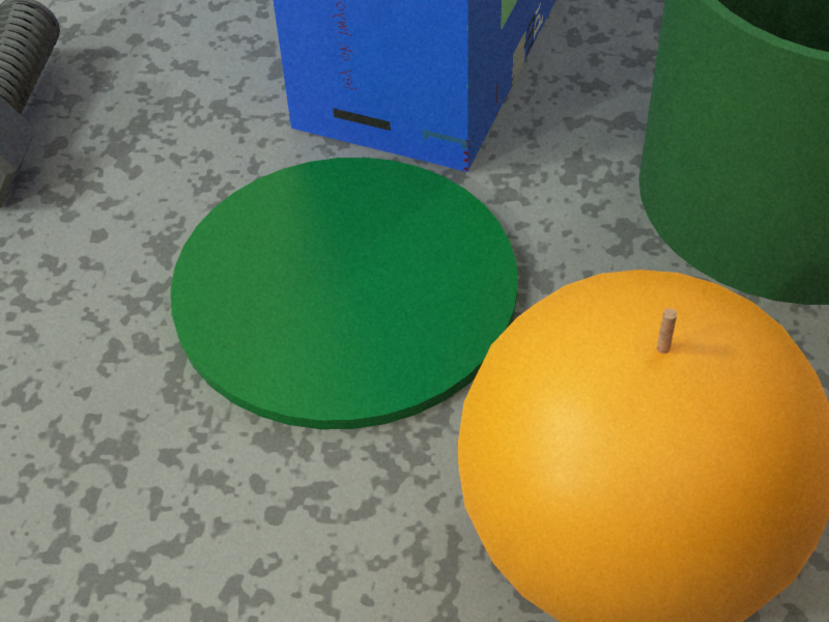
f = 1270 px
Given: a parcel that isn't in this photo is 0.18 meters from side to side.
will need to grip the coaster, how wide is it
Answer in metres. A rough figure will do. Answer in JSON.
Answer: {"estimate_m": 0.09}
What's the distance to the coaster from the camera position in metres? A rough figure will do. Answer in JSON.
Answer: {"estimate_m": 0.33}
